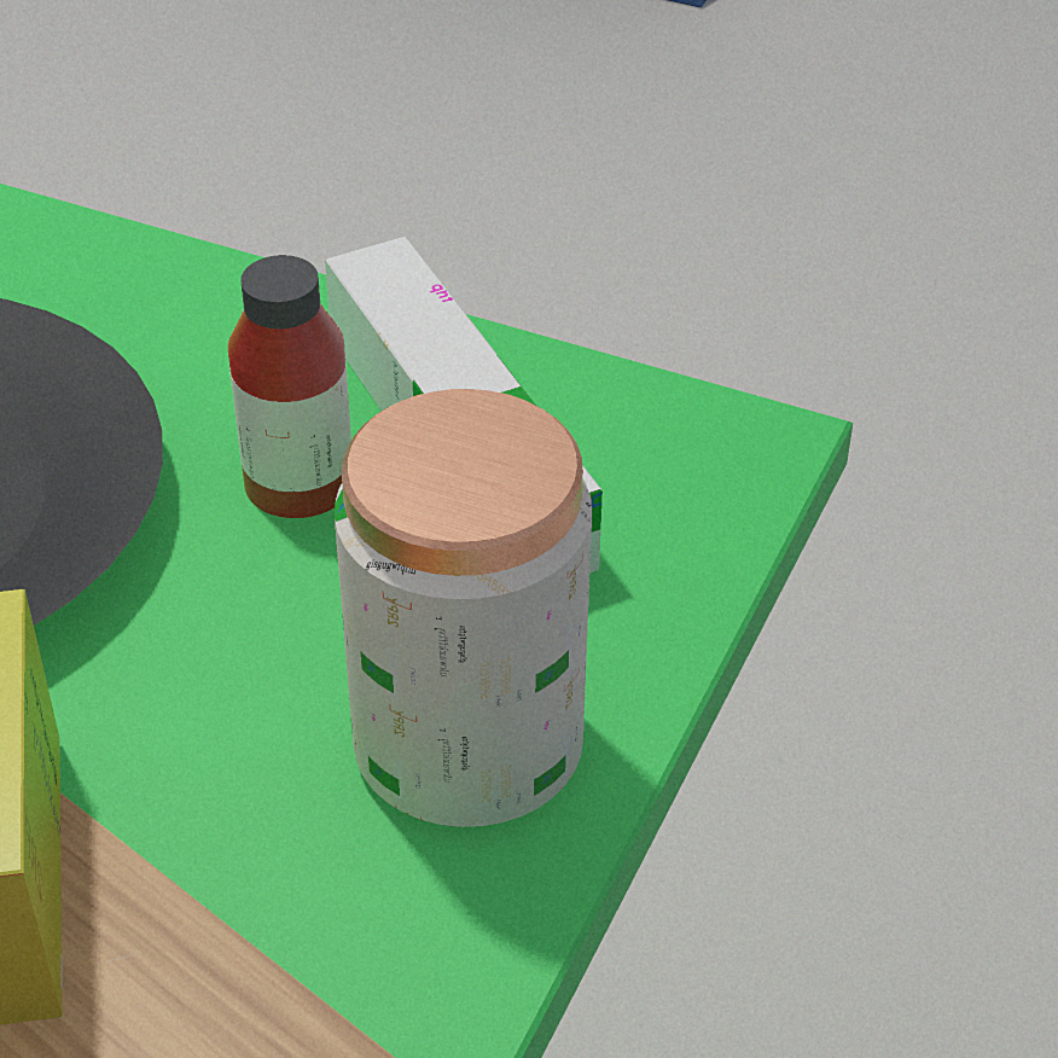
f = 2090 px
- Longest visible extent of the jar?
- about 156mm
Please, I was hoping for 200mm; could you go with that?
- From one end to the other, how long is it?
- about 156mm
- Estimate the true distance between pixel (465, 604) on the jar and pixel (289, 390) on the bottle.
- about 188mm
